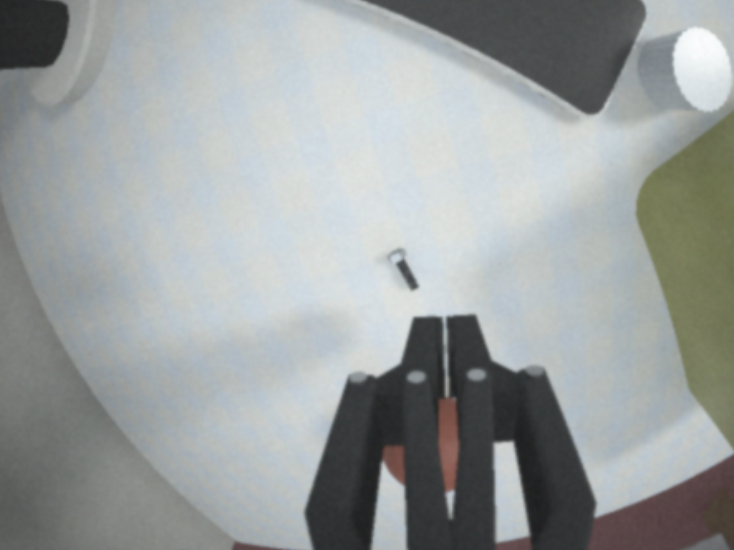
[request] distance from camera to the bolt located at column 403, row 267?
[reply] The bolt located at column 403, row 267 sits 16.1 cm from the camera.
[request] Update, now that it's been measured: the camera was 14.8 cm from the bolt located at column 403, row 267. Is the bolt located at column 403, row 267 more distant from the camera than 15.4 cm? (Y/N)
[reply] N.
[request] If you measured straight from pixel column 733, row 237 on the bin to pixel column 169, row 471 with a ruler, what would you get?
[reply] From pixel column 733, row 237 on the bin to pixel column 169, row 471 it is 43.7 cm.
